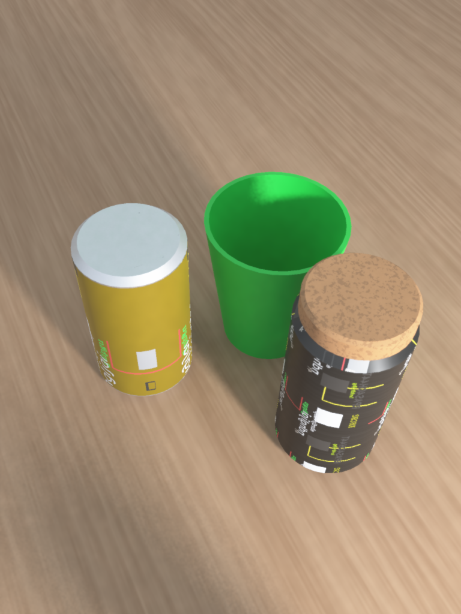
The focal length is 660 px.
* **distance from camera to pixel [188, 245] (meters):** 0.54
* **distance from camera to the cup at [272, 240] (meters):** 0.47
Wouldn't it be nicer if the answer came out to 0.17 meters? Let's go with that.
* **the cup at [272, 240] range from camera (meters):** 0.47
